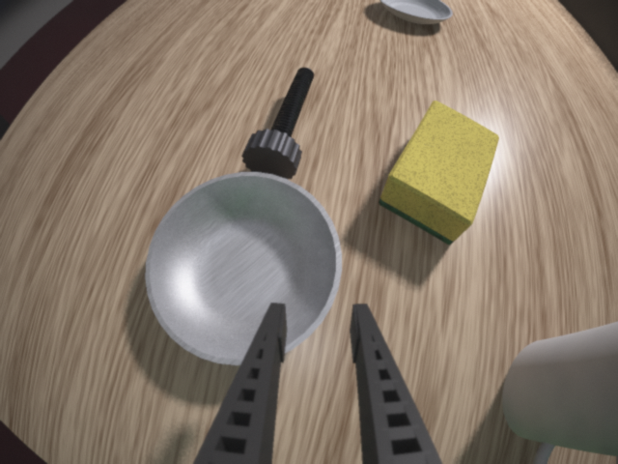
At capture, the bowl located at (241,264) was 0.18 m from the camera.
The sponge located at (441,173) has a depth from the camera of 0.17 m.
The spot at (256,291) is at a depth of 0.173 m.
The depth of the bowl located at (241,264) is 0.18 m.
